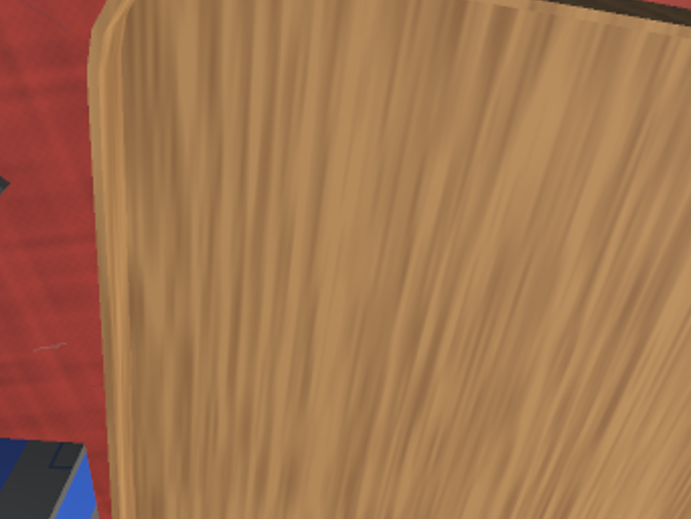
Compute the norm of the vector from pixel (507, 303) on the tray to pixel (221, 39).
0.093 m
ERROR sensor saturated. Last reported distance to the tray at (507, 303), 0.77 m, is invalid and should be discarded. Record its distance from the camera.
0.175 m
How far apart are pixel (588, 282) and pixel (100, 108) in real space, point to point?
0.118 m
